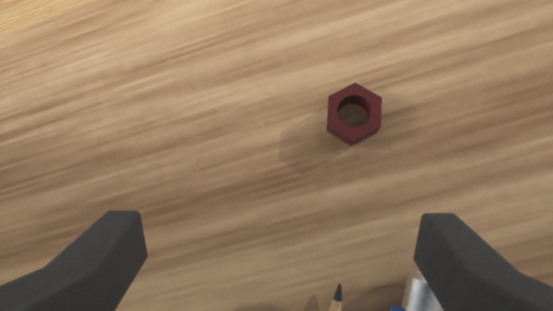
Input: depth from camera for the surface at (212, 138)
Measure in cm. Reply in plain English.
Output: It's about 13 cm away.
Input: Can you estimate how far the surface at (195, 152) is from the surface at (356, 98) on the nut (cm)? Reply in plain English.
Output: Roughly 7 cm.
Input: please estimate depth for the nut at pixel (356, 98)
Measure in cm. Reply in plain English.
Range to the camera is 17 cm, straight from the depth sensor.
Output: Using the given value, 17 cm.
